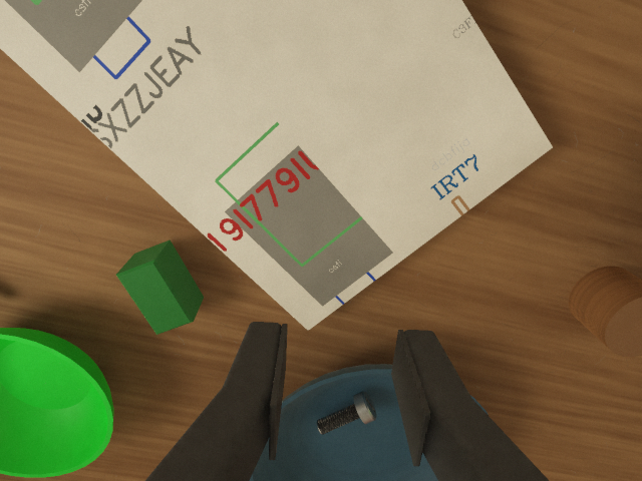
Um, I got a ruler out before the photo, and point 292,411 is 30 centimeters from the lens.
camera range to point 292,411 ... 30 centimeters
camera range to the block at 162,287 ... 23 centimeters
